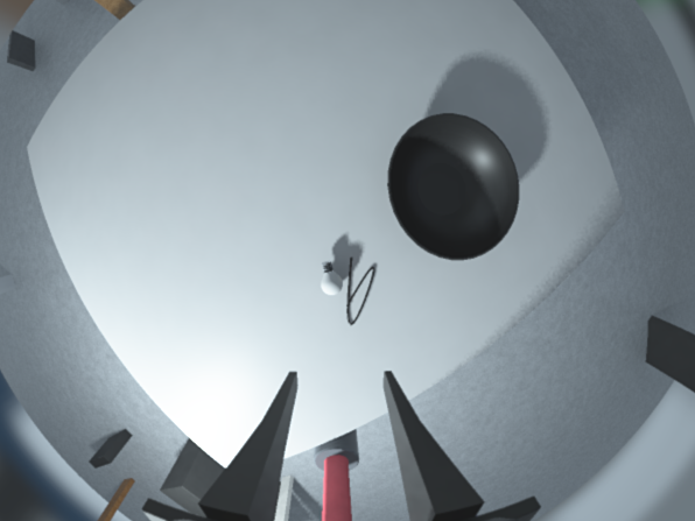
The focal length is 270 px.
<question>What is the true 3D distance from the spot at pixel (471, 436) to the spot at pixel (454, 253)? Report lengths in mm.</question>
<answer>1614 mm</answer>
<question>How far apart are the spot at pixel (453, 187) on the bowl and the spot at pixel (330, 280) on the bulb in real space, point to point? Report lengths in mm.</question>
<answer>220 mm</answer>
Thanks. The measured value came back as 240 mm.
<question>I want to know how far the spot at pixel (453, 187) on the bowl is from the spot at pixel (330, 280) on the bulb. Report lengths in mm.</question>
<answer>240 mm</answer>
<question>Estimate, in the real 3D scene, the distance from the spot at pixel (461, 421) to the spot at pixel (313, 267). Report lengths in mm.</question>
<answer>1613 mm</answer>
